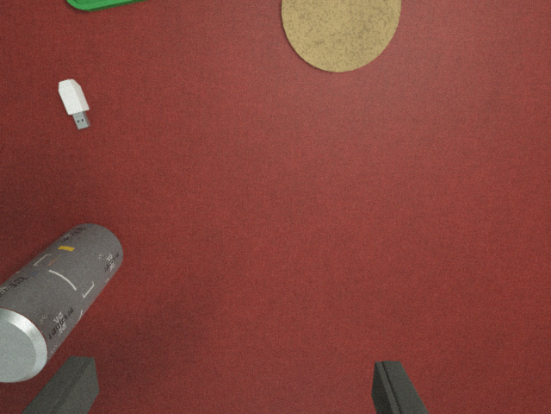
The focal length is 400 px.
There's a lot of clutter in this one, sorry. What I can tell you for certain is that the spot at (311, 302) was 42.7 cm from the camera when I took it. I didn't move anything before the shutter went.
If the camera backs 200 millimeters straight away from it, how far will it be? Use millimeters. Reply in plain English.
That would be 627 millimeters.

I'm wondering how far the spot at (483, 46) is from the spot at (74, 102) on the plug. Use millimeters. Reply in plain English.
Taking depth into account, the spot at (74, 102) on the plug and the spot at (483, 46) are 354 millimeters apart.

